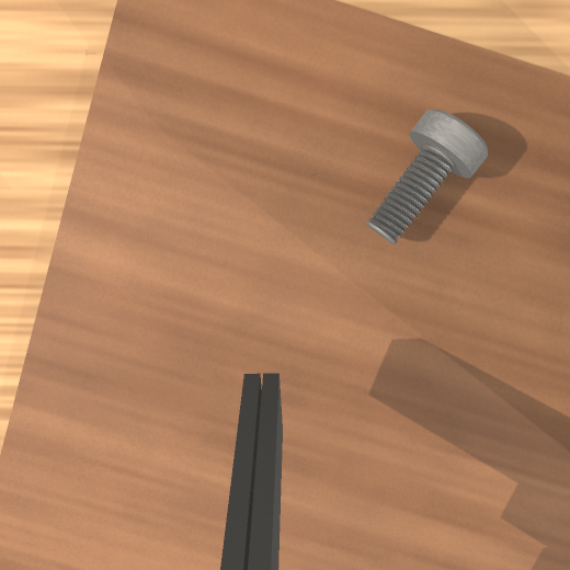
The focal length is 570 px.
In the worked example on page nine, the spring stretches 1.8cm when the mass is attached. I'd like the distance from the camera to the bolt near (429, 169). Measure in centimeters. 13.9 centimeters
